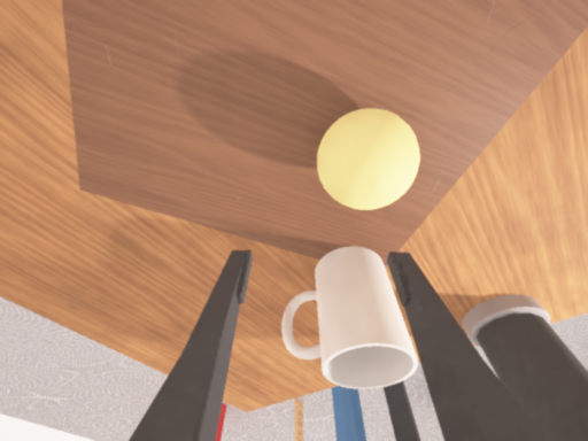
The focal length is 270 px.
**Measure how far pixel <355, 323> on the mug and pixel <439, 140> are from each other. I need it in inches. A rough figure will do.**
6 inches

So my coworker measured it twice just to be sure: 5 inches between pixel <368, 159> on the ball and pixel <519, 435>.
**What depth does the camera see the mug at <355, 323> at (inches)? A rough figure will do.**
8 inches

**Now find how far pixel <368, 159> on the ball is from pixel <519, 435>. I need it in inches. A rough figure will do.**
5 inches

